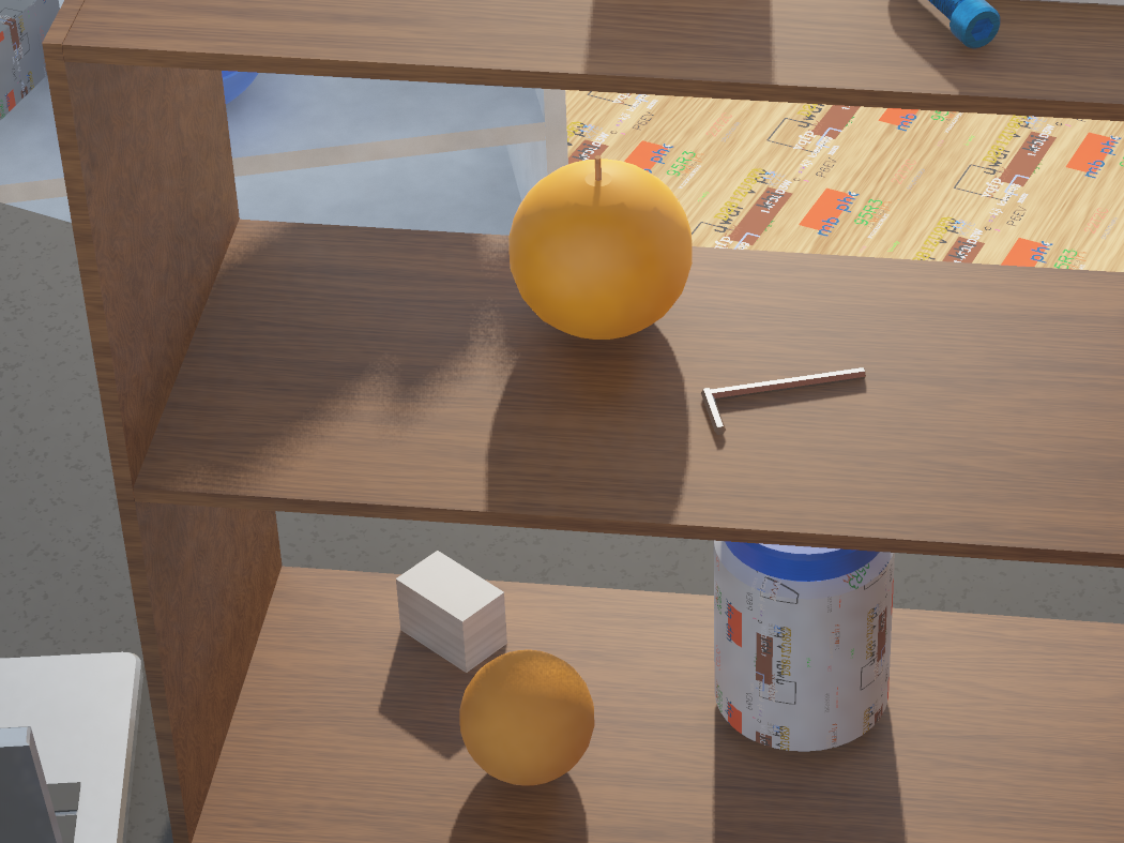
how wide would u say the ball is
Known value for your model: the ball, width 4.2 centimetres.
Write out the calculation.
True size = 4.2 cm (from the question)
No estimate is needed, so the answer is 4.2 cm.
